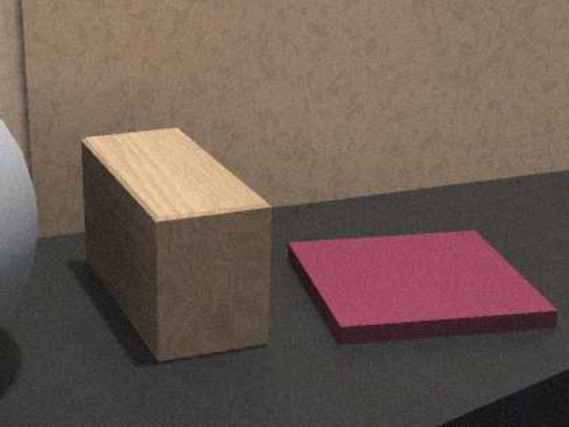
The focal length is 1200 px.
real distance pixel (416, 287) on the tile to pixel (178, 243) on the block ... 67 millimeters
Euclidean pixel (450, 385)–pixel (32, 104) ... 132 millimeters
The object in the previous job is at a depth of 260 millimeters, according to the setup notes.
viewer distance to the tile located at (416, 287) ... 288 millimeters
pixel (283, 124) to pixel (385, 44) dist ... 37 millimeters
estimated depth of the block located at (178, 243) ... 248 millimeters
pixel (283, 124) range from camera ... 342 millimeters
